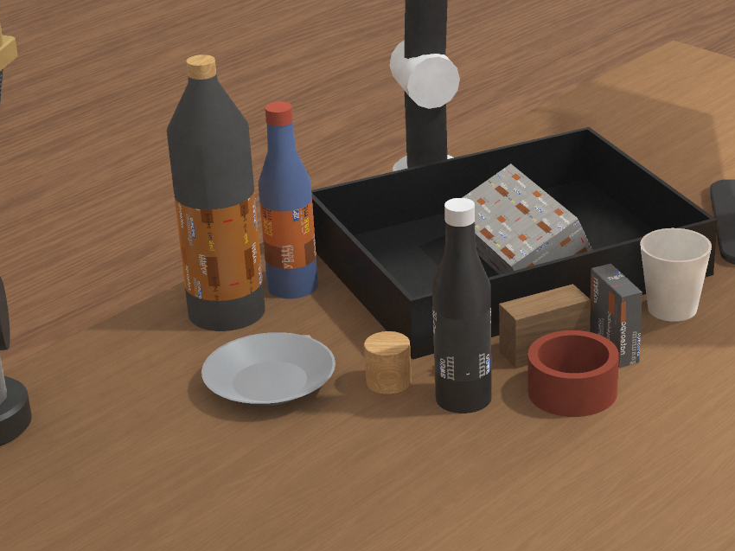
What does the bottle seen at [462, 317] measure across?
~6 cm.

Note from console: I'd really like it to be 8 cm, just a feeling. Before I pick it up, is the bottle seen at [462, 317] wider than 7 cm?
No.

